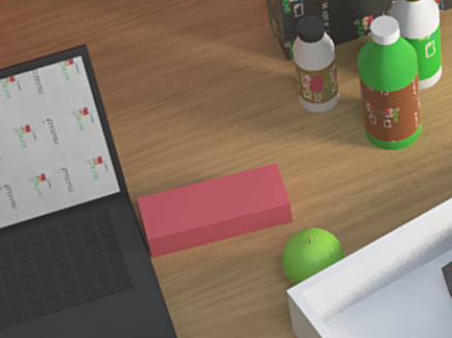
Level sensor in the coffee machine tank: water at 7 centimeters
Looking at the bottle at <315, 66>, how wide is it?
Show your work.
Depth ~ 210.6 cm
Endpoints: (295, 66), (334, 61)
Apparent span = sqrt((334 - 295)**2 + (66 - 61)**2) = 39 px
Focal length ~ 1880 px
True span = depth * apparent span / focal length = 210.6 * 39 / 1880 = 4.4 cm
